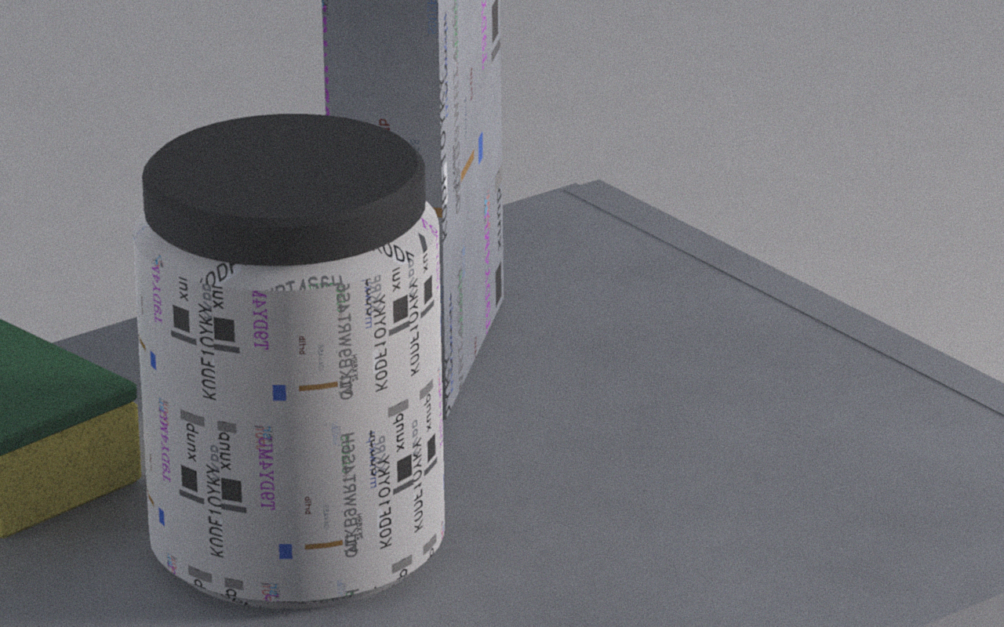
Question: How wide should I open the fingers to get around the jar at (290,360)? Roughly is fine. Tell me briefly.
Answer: Close to 3in.

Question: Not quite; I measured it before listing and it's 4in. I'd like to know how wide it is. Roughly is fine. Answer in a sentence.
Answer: The stated value is 4in.

